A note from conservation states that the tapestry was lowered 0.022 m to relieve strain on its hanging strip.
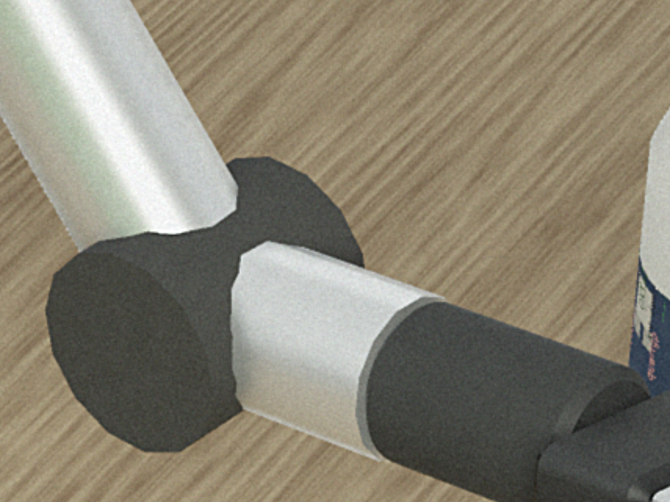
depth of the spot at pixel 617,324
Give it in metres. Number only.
1.82
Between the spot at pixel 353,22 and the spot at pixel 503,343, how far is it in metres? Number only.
0.68
